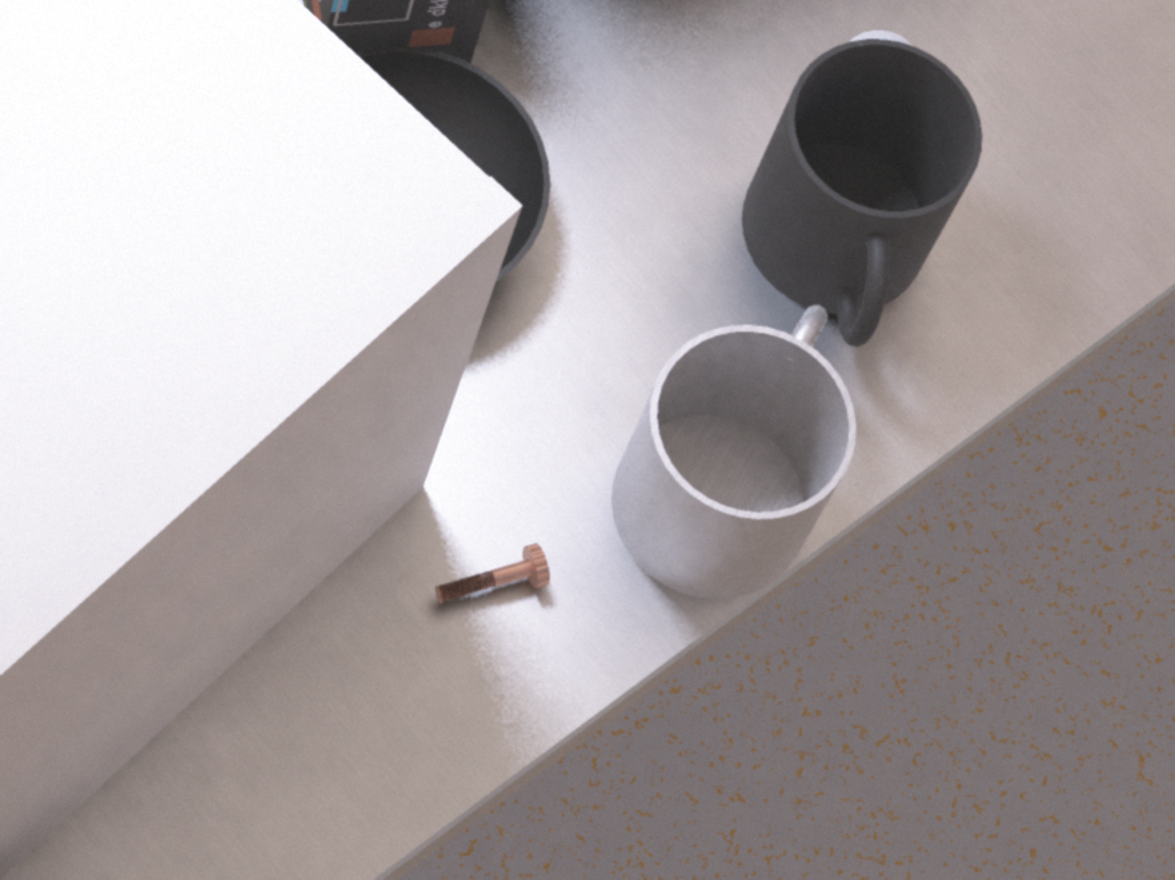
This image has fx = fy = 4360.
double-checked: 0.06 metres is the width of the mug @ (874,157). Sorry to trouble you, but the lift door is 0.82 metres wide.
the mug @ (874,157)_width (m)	0.06
